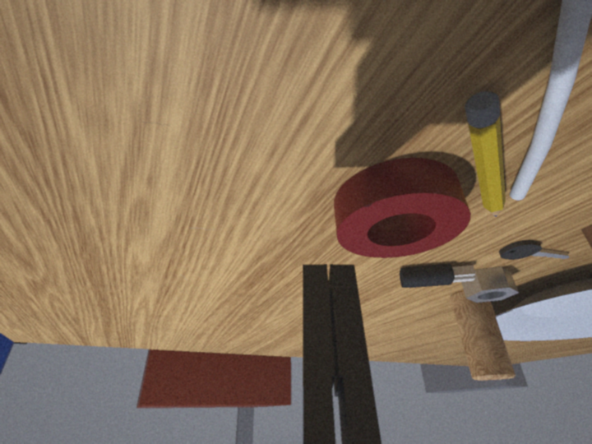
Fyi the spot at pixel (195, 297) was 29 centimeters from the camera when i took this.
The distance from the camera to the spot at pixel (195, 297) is 29 centimeters.
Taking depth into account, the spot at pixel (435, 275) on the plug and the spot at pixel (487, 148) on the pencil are 13 centimeters apart.
